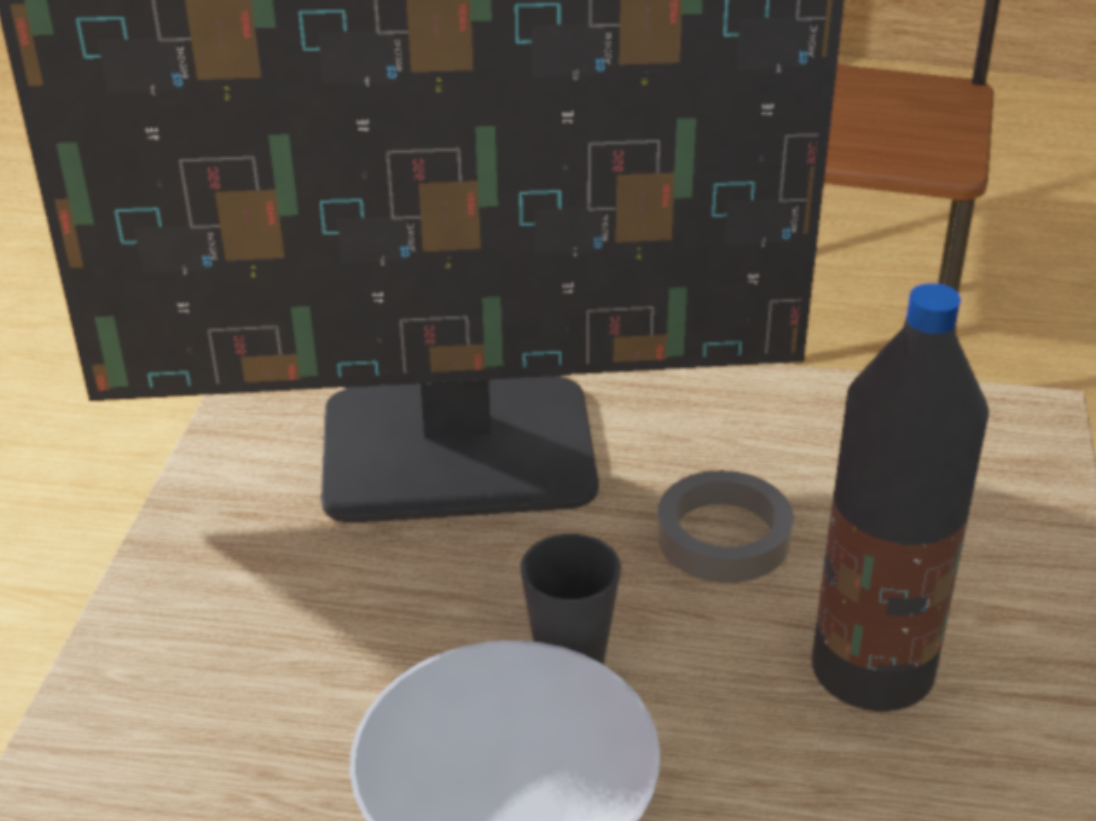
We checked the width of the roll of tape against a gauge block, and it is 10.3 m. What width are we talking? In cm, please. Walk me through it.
10.3 m can't be right, so I'll go by the picture.
Depth: about 120.0 cm
Edges: (657, 526), (792, 526)
Span in pixels = 792 - 657 = 135 px
Focal length: about 1580 px
Real span = depth * span in pixels / focal length = 120.0 * 135 / 1580 = 10.3 cm
